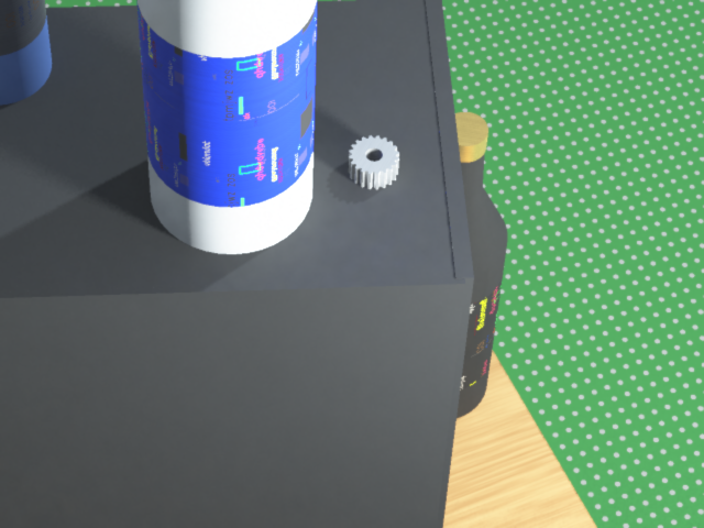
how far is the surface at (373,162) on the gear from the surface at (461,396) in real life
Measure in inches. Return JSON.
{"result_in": 19.8}
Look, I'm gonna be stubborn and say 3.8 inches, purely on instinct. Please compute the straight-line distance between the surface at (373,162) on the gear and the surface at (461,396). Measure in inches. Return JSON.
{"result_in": 19.8}
